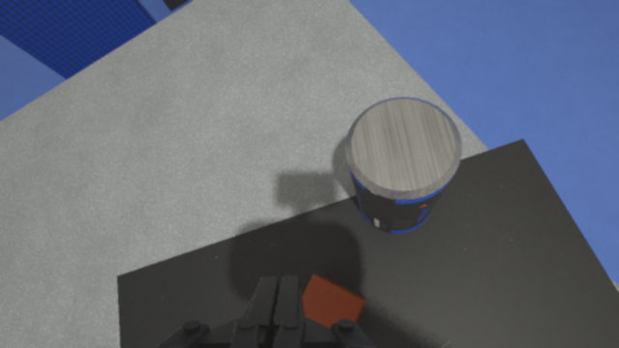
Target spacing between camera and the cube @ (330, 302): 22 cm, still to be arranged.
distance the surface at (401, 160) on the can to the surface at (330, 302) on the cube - 12.3 cm
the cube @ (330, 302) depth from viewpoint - 24.2 cm
